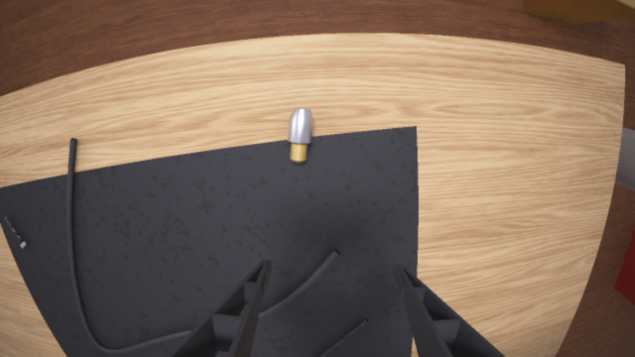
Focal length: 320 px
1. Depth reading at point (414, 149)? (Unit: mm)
around 229 millimetres
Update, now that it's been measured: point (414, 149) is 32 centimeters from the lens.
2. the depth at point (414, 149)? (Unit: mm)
320 millimetres
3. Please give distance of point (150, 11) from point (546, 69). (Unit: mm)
around 1767 millimetres
